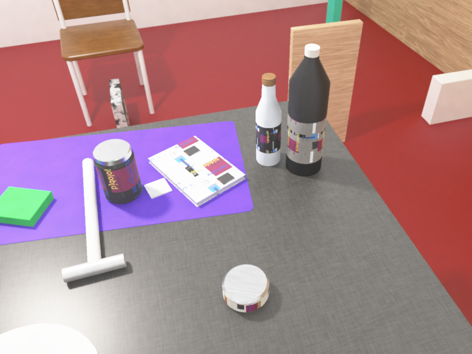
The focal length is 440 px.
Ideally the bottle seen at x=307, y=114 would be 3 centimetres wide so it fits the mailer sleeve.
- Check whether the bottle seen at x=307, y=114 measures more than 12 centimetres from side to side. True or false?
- false
